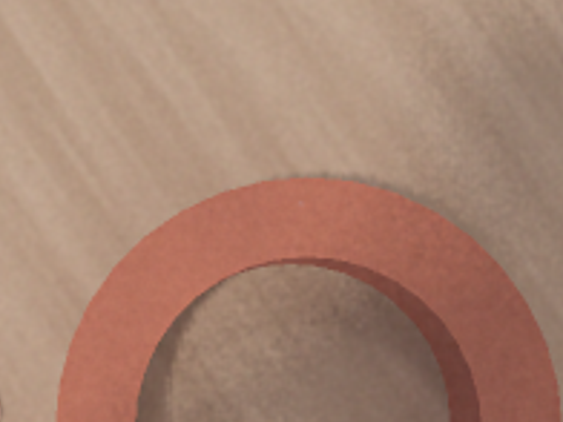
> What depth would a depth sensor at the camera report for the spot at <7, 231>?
Roughly 266 mm.
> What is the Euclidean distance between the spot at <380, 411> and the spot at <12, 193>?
Roughly 103 mm.
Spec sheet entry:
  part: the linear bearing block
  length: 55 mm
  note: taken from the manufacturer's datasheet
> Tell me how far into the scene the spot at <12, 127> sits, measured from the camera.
Roughly 269 mm.
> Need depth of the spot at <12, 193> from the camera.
Roughly 267 mm.
